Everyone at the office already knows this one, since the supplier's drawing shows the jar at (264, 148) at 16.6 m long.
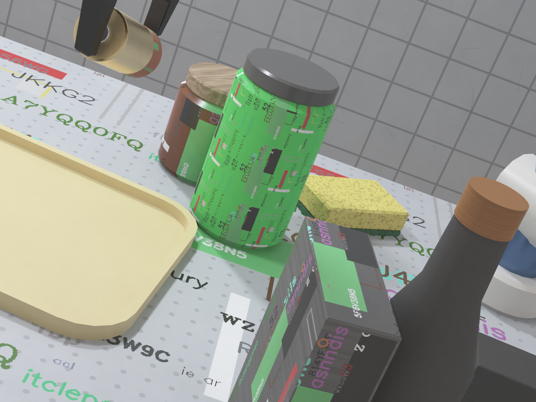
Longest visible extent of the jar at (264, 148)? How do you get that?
16.6 m can't be right, so I'll go by the picture.
Distance from the camera ~ 80.0 cm
Opposite edges: (225, 242), (299, 56)
Apparent size = sqrt((299 - 225)**2 + (242 - 56)**2) = 200 px
Focal length ~ 960 px
Actual size = distance from the camera * apparent size / focal length = 80.0 * 200 / 960 = 16.7 cm
